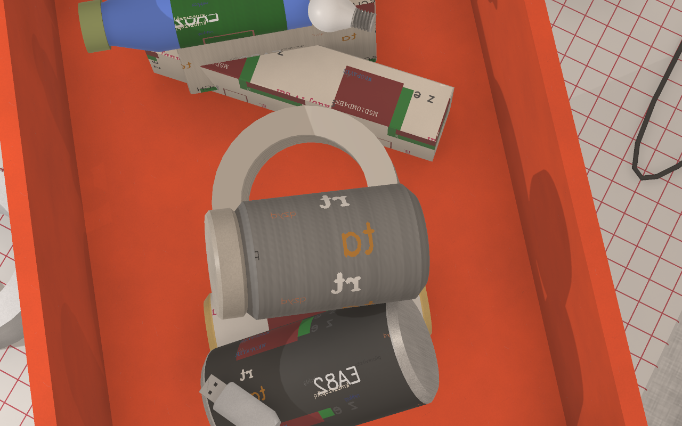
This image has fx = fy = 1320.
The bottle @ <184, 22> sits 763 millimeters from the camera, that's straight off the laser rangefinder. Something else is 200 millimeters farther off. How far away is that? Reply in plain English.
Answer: Going by the figure you gave, it's 963 millimeters.
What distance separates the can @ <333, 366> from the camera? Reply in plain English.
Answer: 711 millimeters from the camera.
